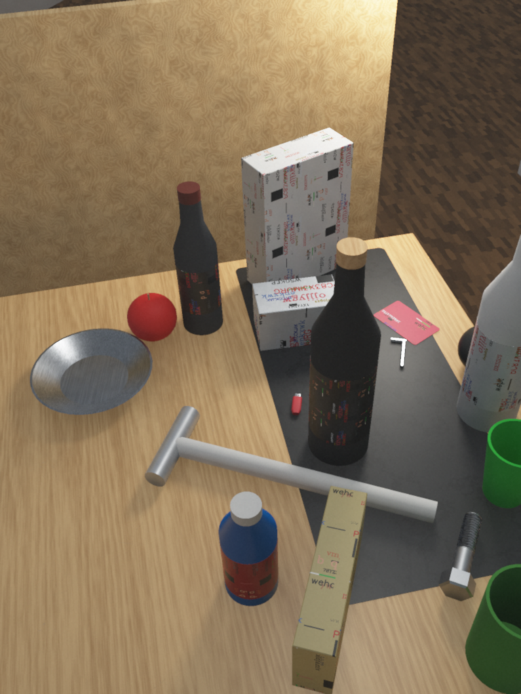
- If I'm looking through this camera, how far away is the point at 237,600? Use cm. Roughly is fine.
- 75 cm or so.
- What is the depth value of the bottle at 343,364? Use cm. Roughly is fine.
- Its depth is about 76 cm.
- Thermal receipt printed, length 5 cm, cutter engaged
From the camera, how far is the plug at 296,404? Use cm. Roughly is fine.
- Roughly 95 cm.
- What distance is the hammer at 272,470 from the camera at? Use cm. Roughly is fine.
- That's 85 cm.
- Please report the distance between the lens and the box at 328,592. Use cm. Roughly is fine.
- Depth: 67 cm.
